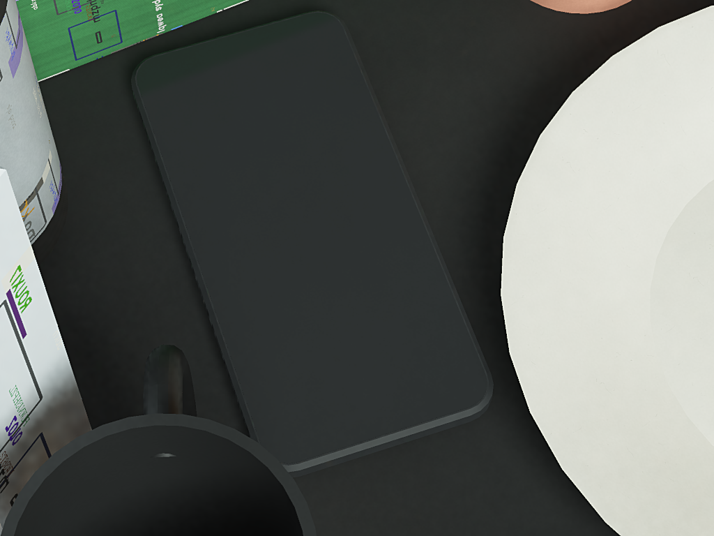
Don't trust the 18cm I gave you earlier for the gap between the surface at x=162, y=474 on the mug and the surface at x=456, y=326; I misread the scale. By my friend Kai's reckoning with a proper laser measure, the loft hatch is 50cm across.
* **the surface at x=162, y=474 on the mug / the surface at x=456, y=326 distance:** 13cm
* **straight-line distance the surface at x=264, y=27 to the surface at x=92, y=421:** 15cm
